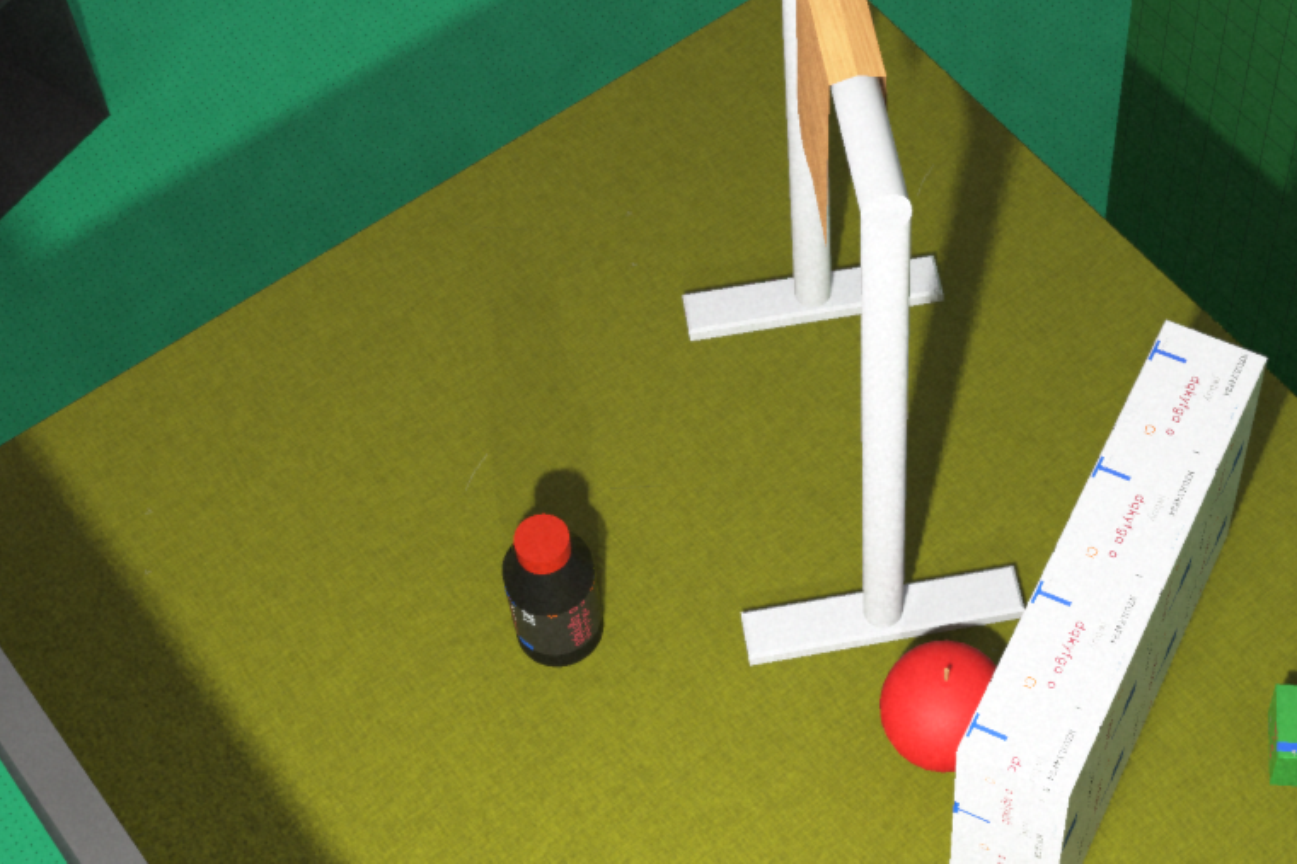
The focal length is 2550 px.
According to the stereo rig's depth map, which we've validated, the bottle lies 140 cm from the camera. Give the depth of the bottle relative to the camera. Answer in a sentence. The depth is 140 cm.
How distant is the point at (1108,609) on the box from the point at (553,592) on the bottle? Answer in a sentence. It comes to 32 cm.
